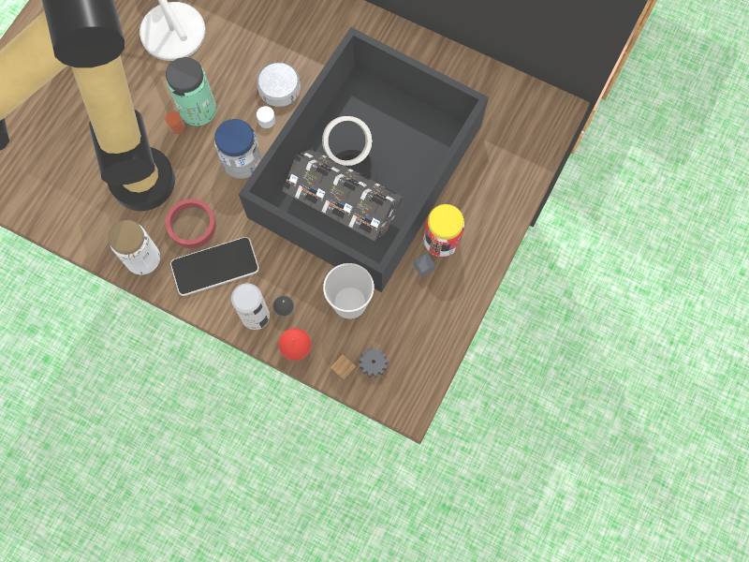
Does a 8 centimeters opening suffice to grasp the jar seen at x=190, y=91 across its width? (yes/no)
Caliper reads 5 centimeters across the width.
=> yes
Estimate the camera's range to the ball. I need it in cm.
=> 117
